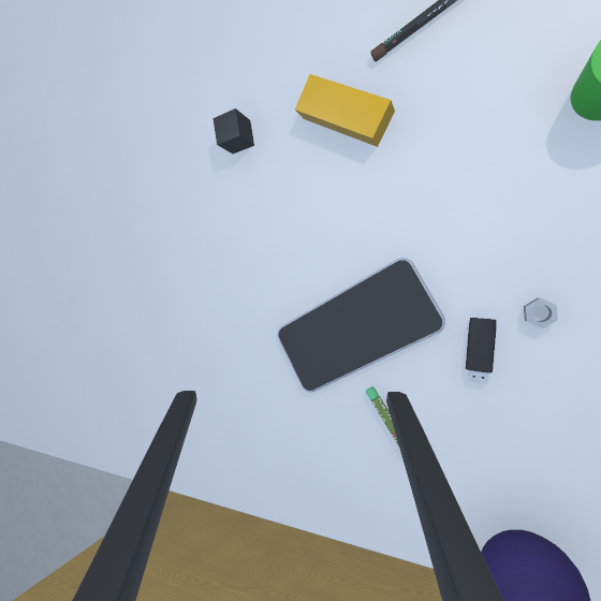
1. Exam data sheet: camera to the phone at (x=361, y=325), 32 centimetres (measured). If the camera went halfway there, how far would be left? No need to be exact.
16 centimetres
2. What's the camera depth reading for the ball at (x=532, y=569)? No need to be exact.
23 centimetres
